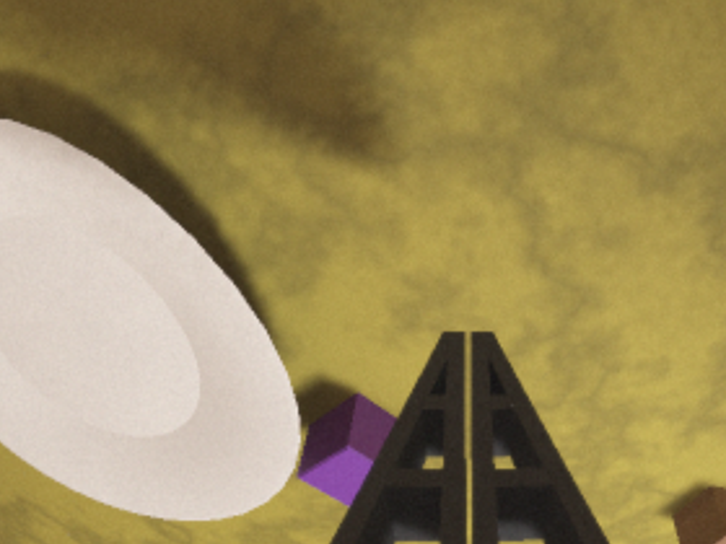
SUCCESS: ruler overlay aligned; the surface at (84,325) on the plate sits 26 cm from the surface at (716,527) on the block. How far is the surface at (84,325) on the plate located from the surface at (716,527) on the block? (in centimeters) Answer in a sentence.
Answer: You said it's 26 cm.
